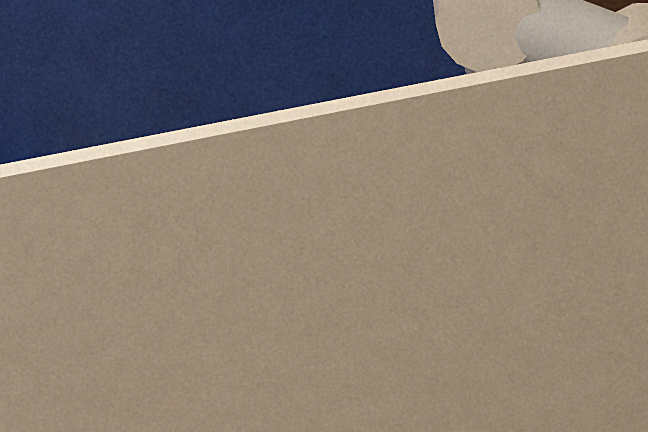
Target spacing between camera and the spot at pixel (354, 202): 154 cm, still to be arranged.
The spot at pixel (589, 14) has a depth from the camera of 276 cm.
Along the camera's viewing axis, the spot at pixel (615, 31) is 275 cm out.
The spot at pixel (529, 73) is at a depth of 198 cm.
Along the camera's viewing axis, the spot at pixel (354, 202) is 195 cm out.
